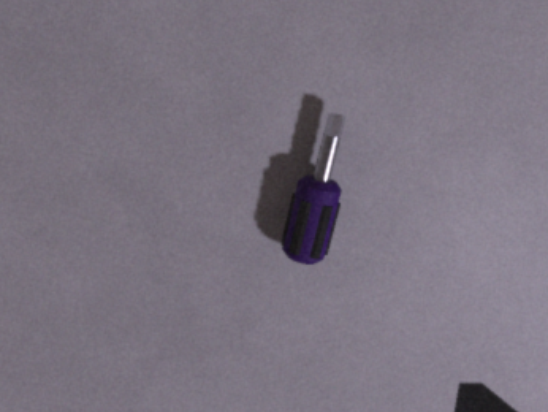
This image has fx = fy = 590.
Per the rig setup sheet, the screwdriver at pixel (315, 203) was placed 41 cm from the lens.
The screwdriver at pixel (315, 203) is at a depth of 41 cm.
